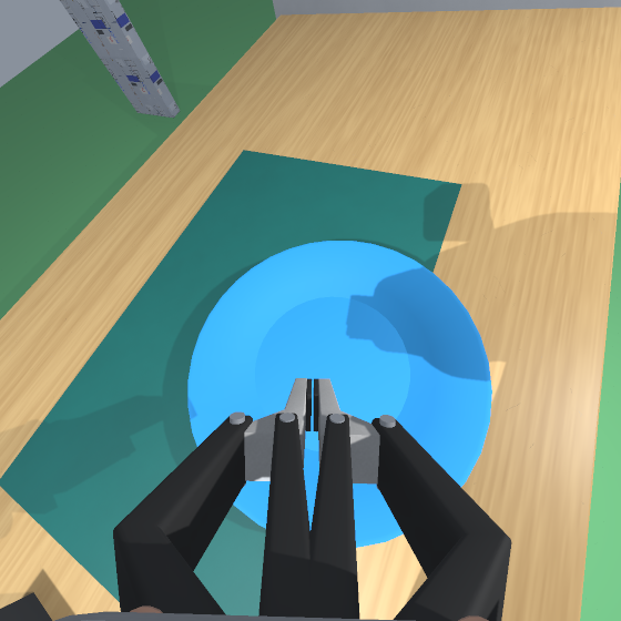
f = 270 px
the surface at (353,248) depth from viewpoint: 23.3 cm
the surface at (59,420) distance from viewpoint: 23.6 cm
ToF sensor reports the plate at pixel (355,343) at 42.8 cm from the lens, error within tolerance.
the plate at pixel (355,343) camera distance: 42.8 cm
